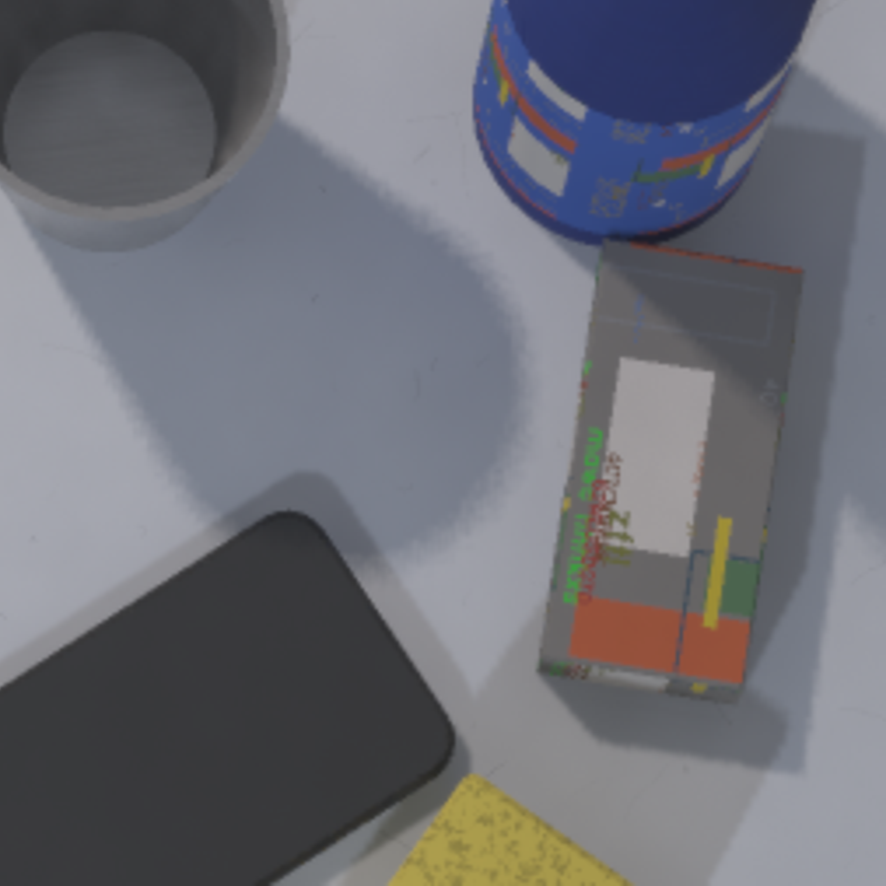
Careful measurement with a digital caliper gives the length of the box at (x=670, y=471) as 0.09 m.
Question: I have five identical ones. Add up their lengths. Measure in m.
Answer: 0.45 m.

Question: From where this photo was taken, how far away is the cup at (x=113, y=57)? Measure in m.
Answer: 1.74 m.

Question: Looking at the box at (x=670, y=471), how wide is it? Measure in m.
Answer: 0.04 m.

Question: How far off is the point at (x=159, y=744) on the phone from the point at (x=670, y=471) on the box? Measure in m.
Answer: 0.12 m.

